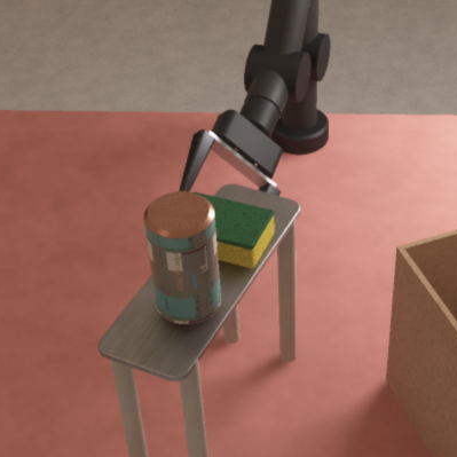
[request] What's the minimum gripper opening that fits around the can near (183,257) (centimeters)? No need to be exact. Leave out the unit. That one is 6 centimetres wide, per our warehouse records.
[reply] 6
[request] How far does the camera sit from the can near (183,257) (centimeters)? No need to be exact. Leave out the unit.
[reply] 93
